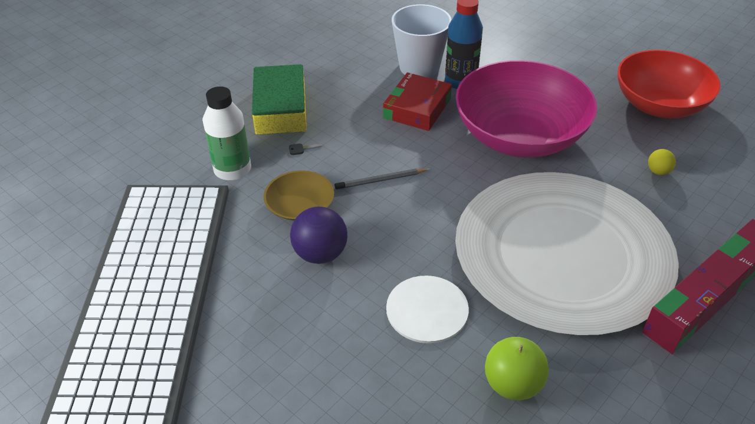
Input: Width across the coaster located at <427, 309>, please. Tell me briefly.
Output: Something like 9.1 cm.
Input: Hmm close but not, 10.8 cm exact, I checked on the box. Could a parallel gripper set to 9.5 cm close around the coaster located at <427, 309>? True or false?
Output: false
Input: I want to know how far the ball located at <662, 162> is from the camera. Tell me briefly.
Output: 115.5 cm.
